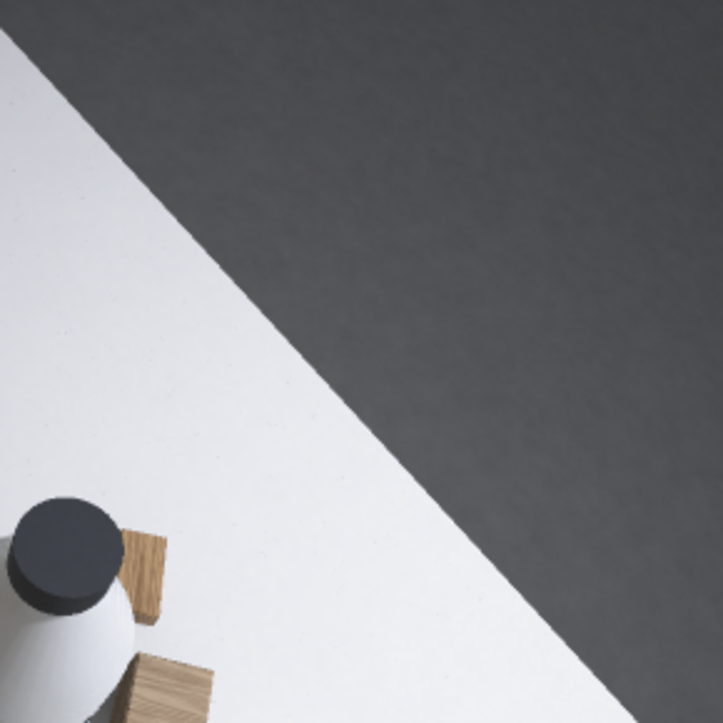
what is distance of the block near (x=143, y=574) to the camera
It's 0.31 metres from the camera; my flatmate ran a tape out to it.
0.31 metres.
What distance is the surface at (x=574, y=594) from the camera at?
~1.167 metres.
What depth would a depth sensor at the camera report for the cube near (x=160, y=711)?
~0.265 metres.
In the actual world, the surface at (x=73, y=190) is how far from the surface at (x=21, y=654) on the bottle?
~0.303 metres.
